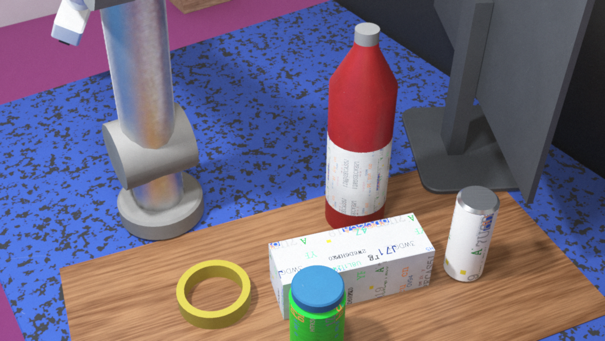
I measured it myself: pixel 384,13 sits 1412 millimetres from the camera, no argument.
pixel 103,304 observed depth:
886 millimetres.
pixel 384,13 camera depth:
1412 millimetres.
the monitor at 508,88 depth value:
889 millimetres.
